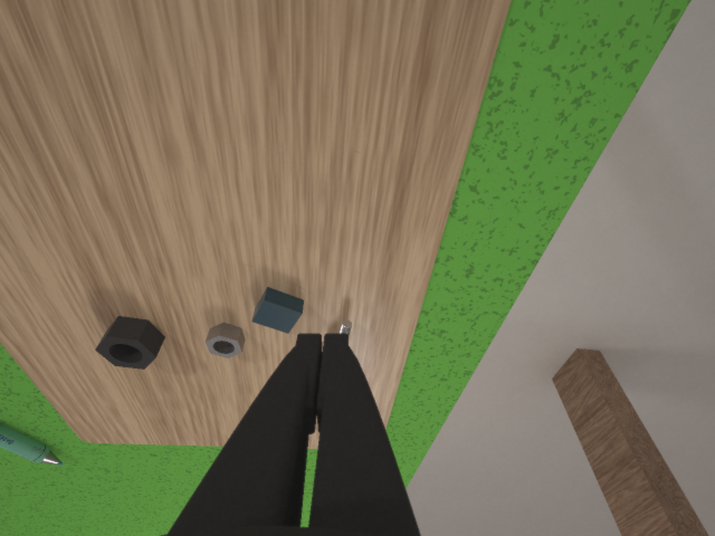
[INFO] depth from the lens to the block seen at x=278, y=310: 281 millimeters
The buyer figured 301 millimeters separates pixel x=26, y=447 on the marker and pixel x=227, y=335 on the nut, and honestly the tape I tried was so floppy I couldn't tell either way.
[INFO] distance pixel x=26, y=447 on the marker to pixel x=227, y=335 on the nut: 320 millimeters
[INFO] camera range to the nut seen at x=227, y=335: 302 millimeters
